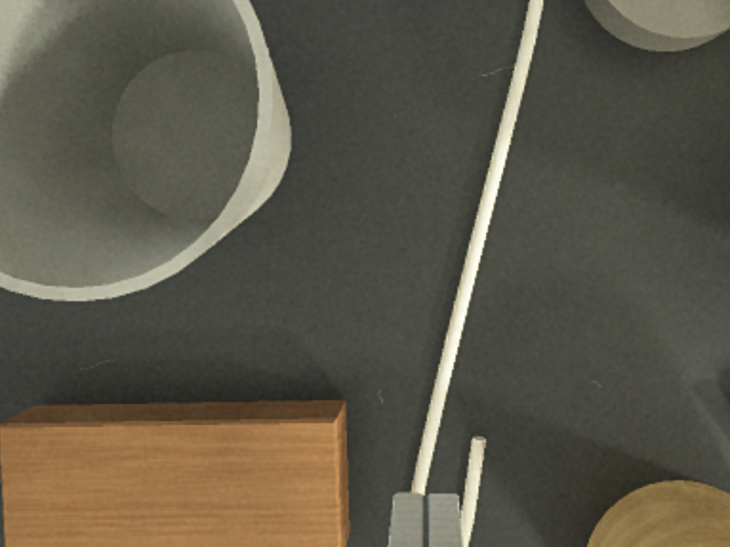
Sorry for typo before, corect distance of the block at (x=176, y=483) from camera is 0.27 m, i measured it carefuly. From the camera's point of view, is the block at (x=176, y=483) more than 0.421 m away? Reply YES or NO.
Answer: NO
